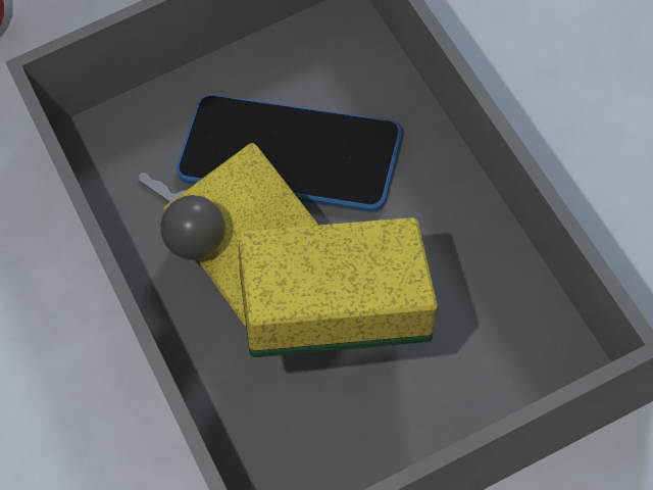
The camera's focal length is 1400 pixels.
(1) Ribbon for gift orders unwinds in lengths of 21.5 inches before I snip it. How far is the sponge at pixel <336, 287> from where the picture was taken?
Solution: The depth of the sponge at pixel <336, 287> is 31.2 inches.
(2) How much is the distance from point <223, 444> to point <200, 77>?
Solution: Measured in 3D, the distance from point <223, 444> to point <200, 77> is 10.9 inches.
